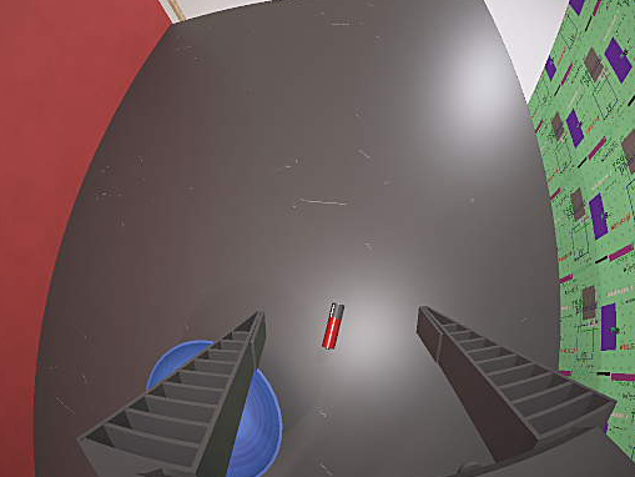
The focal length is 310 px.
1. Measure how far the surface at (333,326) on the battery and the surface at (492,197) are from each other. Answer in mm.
249 millimetres
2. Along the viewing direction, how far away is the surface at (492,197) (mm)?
349 millimetres
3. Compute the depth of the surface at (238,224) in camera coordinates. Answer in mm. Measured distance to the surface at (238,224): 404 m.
Roughly 404 millimetres. The 404 m figure must have the wrong number or unit.
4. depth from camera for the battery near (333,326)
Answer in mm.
325 millimetres
